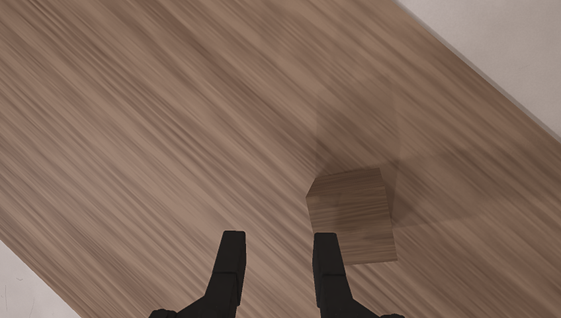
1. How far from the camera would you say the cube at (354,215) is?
0.154 m or so.
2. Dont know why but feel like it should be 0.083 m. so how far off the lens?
Looks like 0.154 m.
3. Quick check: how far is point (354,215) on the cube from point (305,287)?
Roughly 0.084 m.
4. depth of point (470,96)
0.166 m from the camera.
